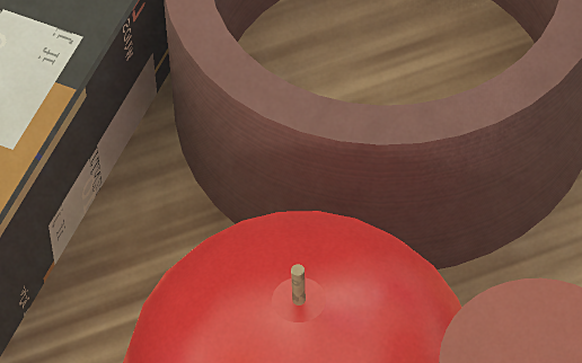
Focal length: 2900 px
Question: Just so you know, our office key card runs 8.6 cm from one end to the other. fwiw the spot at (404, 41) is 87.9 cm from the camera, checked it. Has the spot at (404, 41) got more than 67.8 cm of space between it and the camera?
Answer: Yes.

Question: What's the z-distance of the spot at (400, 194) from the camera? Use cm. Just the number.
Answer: 79.8

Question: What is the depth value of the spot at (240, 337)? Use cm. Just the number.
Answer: 71.9

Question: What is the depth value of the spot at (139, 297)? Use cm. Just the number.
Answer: 82.8

